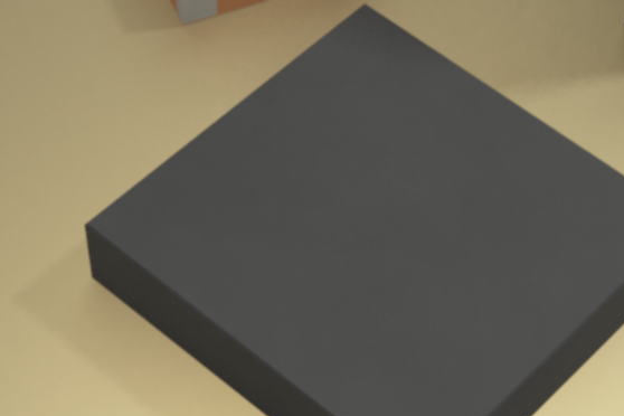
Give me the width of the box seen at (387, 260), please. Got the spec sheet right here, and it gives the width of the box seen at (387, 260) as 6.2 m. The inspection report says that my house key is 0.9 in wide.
6.2 m can't be right. It looks like about 6.2 in.
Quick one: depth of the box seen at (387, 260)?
26.2 in
